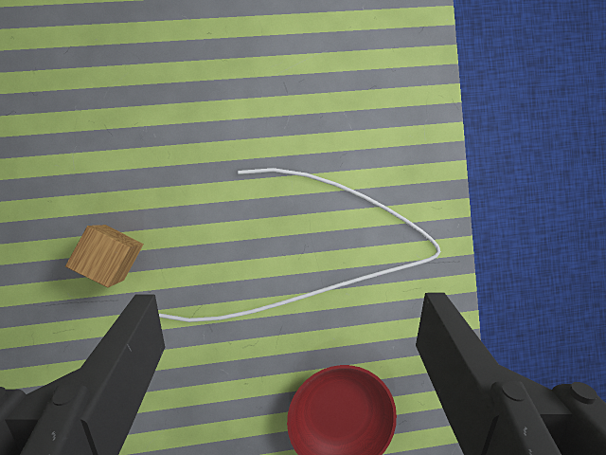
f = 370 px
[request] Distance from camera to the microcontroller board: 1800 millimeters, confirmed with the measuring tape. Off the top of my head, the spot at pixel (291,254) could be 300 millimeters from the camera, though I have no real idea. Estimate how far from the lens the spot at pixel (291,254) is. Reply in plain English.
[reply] Roughly 370 millimeters from the viewpoint.
